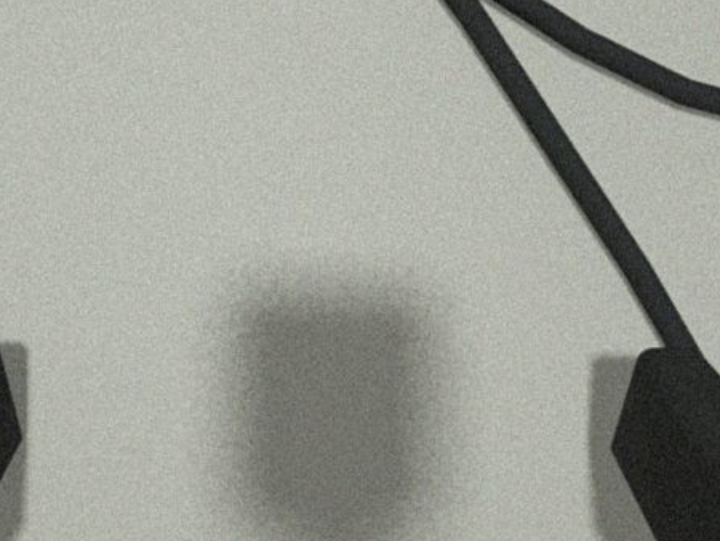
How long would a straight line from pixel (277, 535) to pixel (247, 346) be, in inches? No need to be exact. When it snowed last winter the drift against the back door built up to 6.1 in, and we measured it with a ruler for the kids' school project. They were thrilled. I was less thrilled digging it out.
1
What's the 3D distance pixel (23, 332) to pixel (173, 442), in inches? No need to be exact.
1
